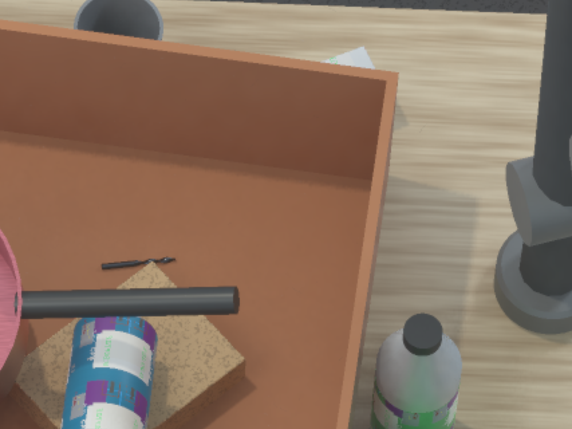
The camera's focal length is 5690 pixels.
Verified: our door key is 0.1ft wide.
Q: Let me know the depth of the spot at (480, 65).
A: 15.2ft.
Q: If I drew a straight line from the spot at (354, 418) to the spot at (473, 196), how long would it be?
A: 0.7ft.
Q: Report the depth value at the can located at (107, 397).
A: 14.3ft.
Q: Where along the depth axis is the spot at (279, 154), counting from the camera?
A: 15ft.
